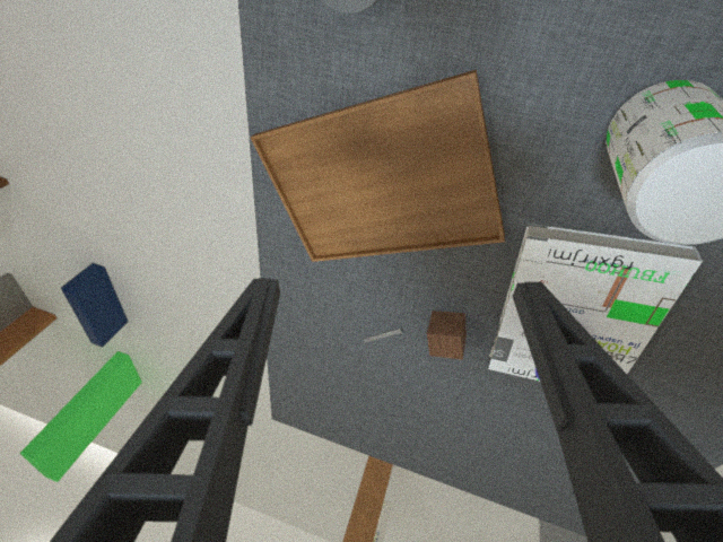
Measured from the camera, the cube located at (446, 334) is 482 millimetres away.
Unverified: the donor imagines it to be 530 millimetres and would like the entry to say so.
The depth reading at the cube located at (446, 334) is 482 millimetres.
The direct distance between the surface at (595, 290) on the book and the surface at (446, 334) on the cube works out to 163 millimetres.
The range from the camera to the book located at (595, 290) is 403 millimetres.
